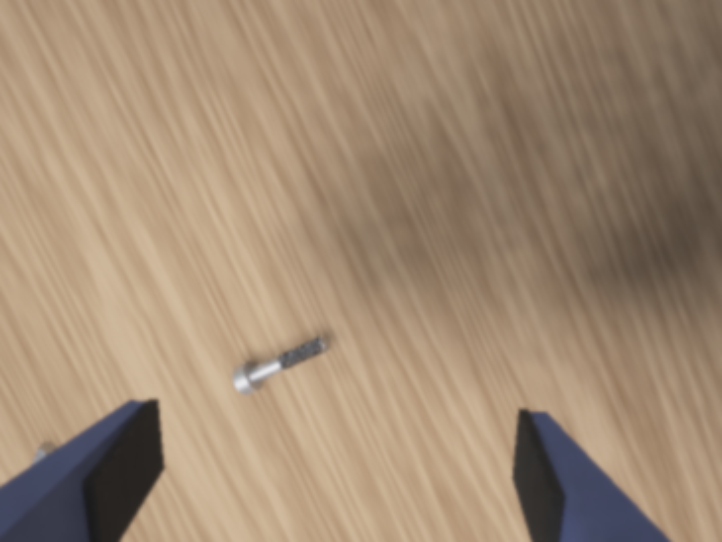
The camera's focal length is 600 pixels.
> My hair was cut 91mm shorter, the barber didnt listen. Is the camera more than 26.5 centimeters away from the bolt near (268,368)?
No.
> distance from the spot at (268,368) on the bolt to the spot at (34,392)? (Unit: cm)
11 centimeters.
